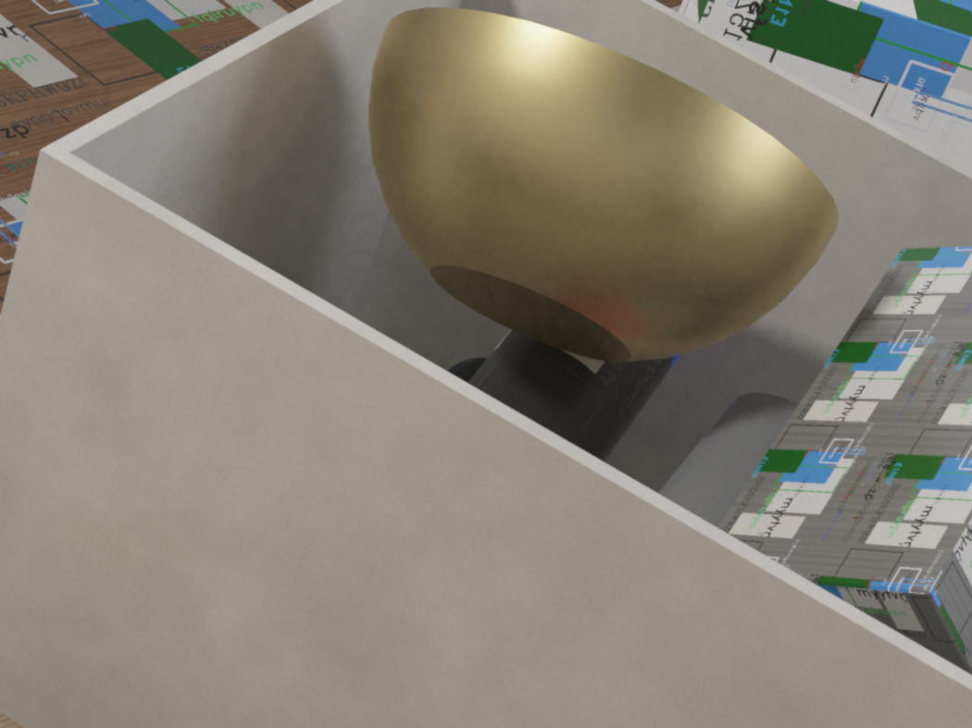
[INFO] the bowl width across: 16 cm
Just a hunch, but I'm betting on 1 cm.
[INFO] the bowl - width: 16 cm
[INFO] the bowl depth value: 77 cm
